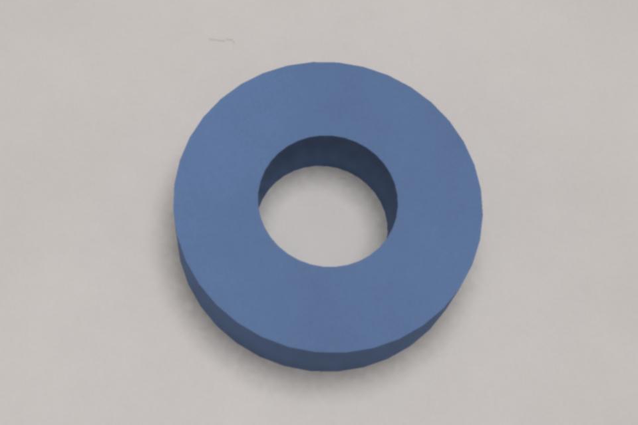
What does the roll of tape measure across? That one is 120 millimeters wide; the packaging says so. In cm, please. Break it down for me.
True size ≈ 12.0 cm (your figure)
There's nothing to calculate: the width is 12.0 cm.
